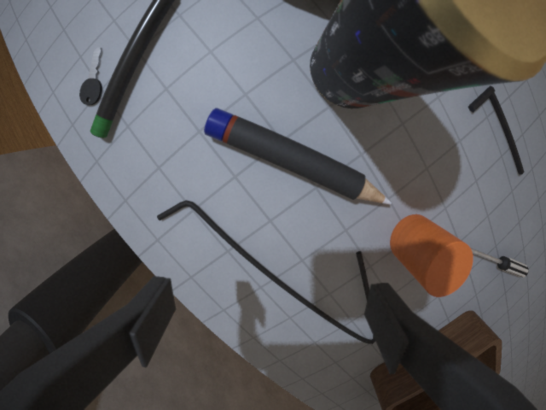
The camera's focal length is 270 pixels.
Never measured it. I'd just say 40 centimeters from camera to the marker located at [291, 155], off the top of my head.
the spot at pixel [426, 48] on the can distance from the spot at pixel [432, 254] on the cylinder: 12 centimeters.
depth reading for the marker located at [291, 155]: 15 centimeters.
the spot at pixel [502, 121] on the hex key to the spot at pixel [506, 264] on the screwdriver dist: 13 centimeters.
